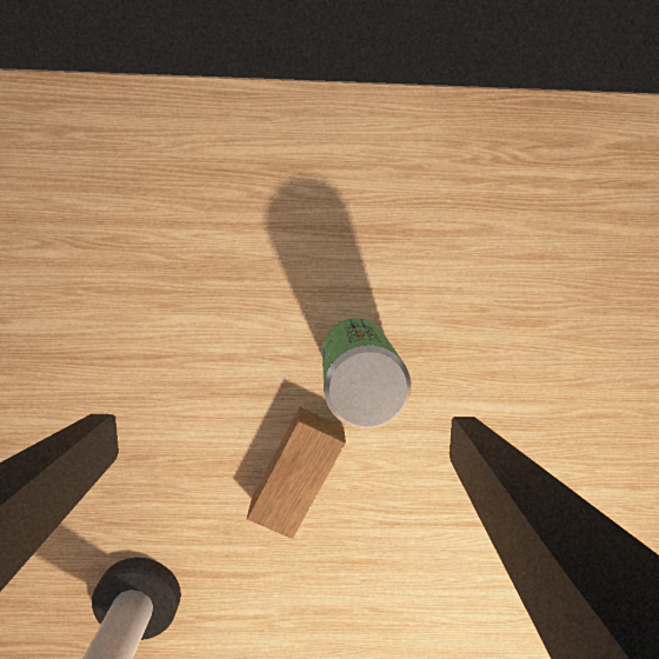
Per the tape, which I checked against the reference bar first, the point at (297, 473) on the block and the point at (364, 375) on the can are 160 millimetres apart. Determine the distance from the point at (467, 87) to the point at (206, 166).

247 millimetres

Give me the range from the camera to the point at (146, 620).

469 millimetres

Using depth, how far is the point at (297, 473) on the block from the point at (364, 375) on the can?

160 millimetres

